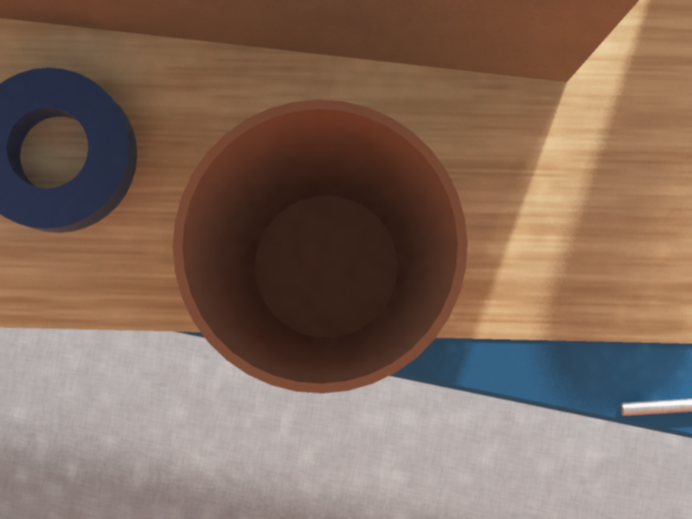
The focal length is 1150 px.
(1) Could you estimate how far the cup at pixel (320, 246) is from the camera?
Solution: approximately 0.463m
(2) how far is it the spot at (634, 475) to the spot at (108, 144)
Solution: approximately 0.853m
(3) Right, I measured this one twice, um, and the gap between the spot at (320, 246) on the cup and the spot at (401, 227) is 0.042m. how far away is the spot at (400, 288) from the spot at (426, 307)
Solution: approximately 0.068m
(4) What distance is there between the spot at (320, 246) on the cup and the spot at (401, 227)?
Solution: 0.042m
